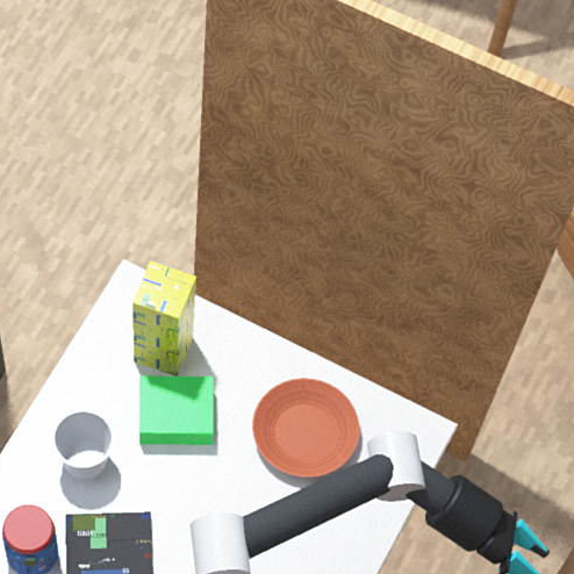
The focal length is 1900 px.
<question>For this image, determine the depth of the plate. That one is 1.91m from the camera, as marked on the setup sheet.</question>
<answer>1.91m.</answer>
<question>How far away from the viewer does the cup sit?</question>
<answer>Approximately 1.91m.</answer>
